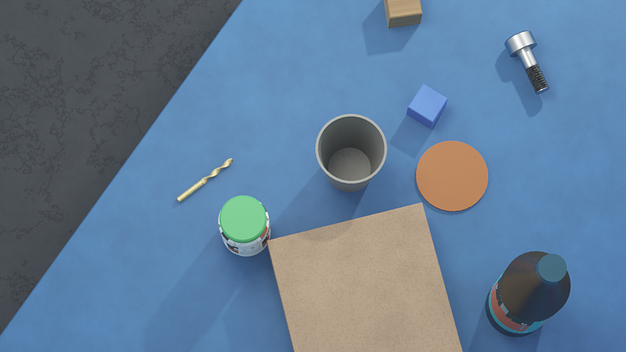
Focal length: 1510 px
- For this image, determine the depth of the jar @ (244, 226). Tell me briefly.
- Depth: 180 cm.
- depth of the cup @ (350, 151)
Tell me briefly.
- About 192 cm.
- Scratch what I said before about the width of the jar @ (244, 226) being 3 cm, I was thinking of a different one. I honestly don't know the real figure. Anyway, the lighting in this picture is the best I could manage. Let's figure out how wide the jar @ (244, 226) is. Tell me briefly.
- 6 cm or so.
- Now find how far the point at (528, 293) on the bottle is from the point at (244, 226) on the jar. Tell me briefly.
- It comes to 36 cm.
